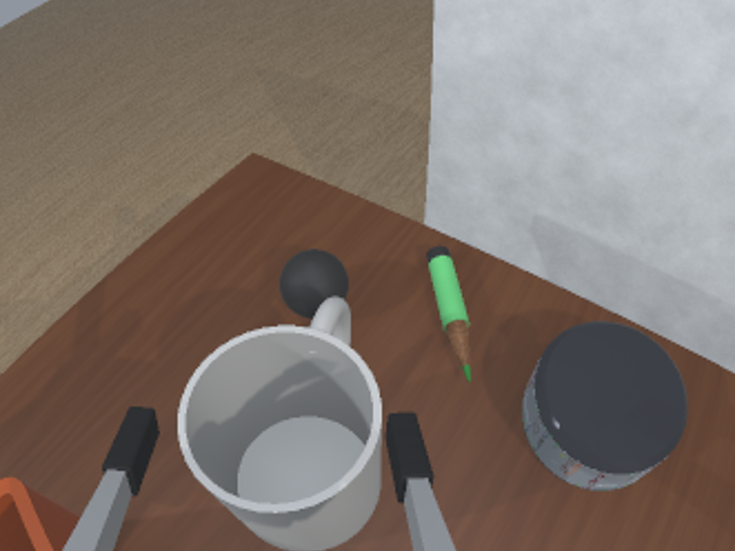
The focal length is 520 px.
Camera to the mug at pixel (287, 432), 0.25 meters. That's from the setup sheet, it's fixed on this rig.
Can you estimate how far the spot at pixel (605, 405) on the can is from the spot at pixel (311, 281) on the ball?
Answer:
Approximately 0.16 meters.
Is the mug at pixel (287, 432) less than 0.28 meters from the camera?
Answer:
Yep.
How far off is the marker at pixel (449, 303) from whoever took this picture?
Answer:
Approximately 0.29 meters.
